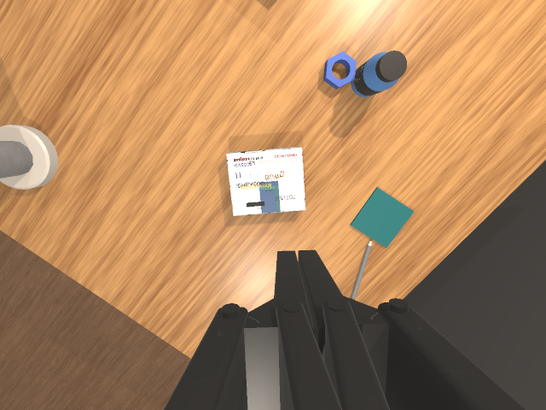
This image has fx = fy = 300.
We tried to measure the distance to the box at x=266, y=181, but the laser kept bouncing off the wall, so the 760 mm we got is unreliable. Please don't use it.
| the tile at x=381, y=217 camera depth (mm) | 456 |
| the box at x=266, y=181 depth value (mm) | 413 |
